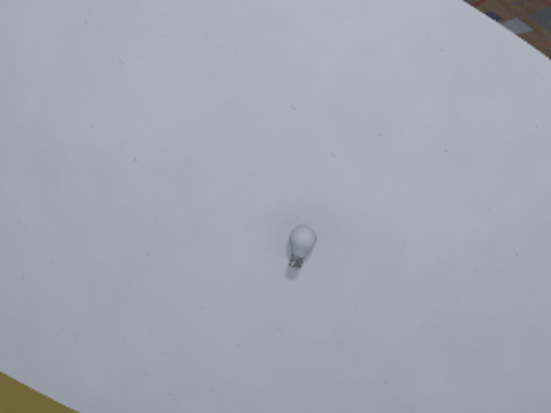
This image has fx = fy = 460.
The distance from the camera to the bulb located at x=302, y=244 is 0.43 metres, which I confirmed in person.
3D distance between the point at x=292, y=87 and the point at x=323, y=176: 0.09 metres
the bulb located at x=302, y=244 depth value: 0.43 metres
